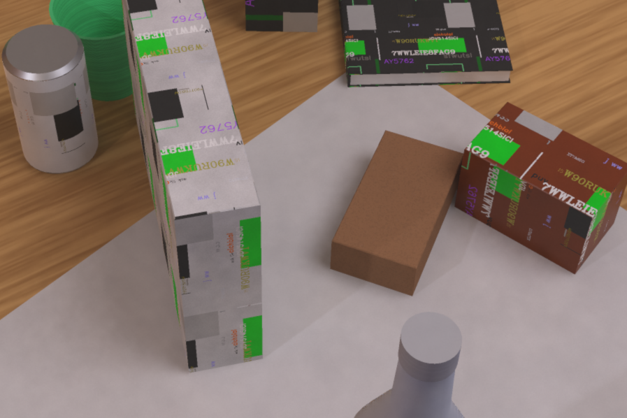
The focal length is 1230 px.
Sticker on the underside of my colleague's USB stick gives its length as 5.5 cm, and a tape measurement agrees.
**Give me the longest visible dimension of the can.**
13.1 cm.

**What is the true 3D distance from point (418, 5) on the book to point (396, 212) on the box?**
27.8 cm.

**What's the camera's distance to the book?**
119.2 cm.

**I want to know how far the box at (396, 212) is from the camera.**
99.4 cm.

